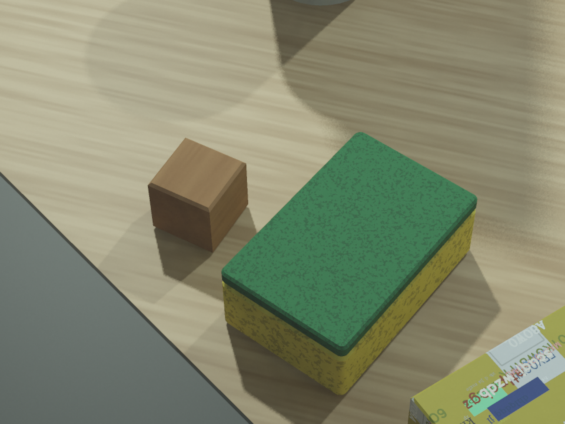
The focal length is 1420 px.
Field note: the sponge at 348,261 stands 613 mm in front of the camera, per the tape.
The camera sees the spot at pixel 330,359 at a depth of 597 mm.
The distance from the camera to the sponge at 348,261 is 613 mm.
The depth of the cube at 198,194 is 645 mm.
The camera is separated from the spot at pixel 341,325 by 593 mm.
